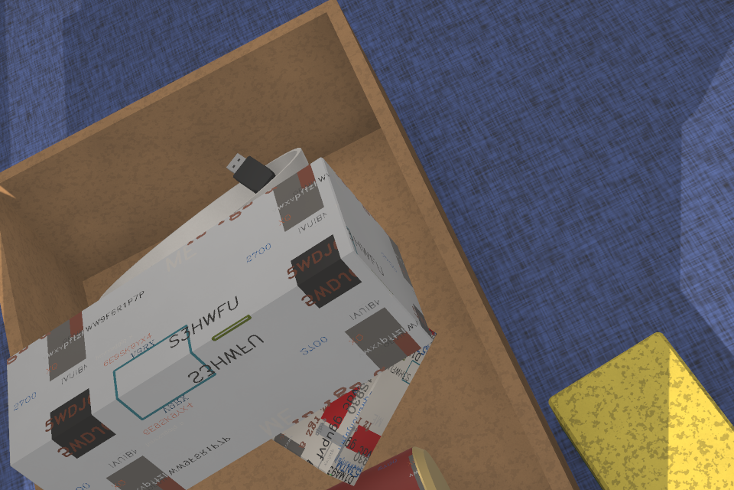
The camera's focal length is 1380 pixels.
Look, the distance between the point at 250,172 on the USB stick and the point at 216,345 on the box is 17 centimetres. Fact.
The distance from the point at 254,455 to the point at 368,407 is 11.5 centimetres.
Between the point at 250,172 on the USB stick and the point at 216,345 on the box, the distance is 17 centimetres.
